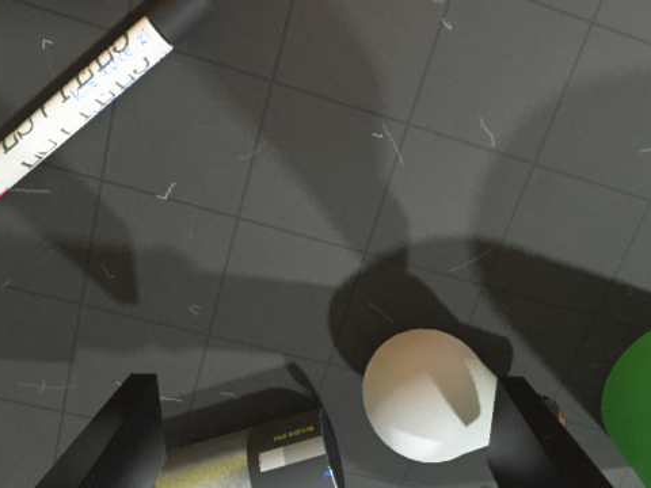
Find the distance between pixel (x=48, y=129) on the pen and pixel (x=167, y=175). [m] roughly 0.029 m
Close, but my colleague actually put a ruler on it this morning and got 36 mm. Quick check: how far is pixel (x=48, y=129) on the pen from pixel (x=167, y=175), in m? 0.036 m
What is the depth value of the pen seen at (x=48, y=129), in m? roughly 0.134 m
